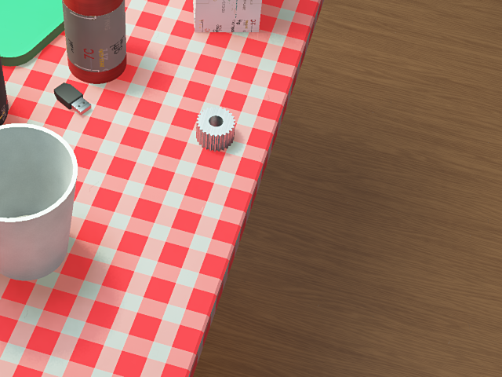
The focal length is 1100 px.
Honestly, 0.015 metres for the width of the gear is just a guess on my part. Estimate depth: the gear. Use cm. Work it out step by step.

True size ~ 3.0 cm
Endpoints: (196, 128), (234, 128)
Size in the image = 234 - 196 = 38 px
Distance = focal length * true size / size in the image = 1100 * 3.0 / 38 = 86.8 cm
